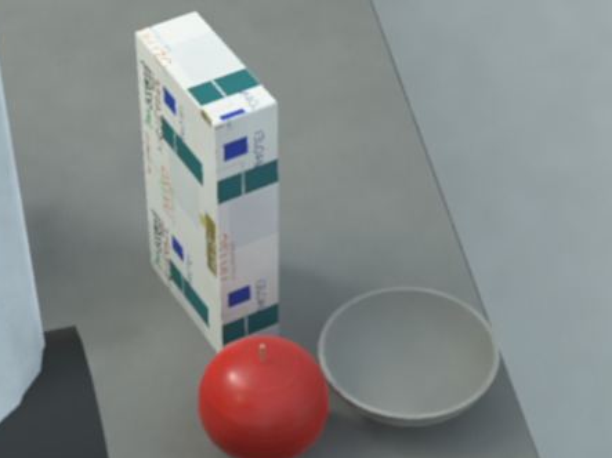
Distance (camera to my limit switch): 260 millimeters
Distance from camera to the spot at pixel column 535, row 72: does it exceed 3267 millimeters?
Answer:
no
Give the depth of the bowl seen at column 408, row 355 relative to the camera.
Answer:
approx. 1114 millimeters
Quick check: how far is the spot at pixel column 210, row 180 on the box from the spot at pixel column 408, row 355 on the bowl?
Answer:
approx. 171 millimeters
